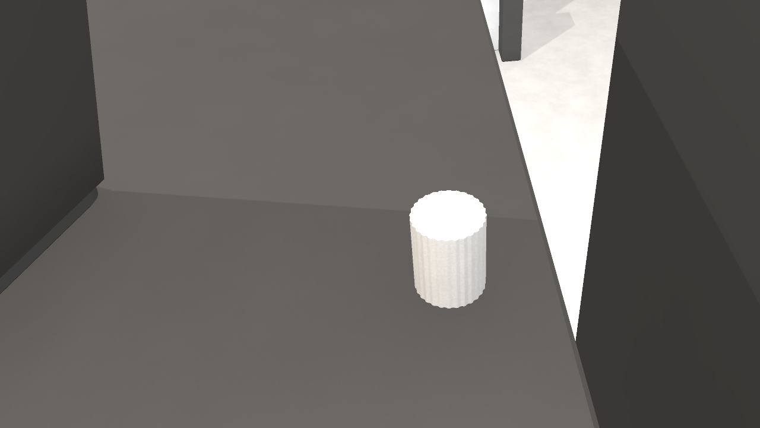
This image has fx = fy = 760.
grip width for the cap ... 0.023 metres
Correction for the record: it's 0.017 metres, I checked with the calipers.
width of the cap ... 0.017 metres
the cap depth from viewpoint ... 0.17 metres
